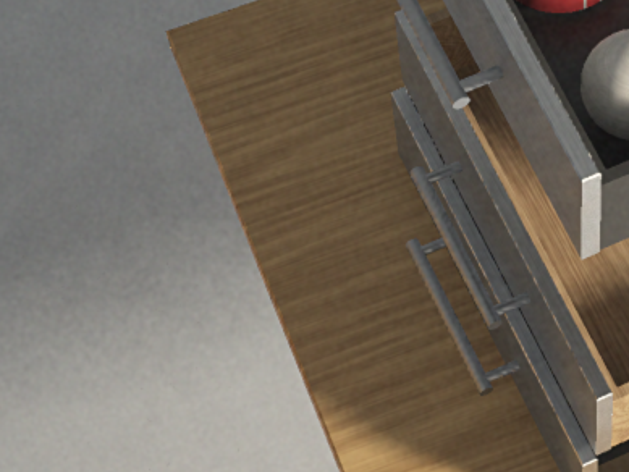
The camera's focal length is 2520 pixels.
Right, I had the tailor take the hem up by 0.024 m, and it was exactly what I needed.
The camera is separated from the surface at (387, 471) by 1.9 m.
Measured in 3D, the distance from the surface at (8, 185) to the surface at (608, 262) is 1.29 m.
